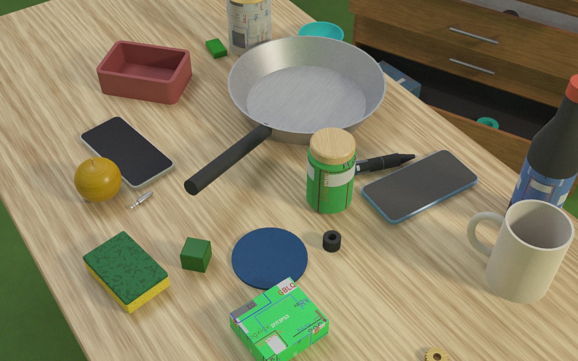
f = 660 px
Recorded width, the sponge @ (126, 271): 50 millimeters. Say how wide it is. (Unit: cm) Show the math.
Real span ≈ 5.0 cm, as given
No estimate is needed, so the answer is 5.0 cm.
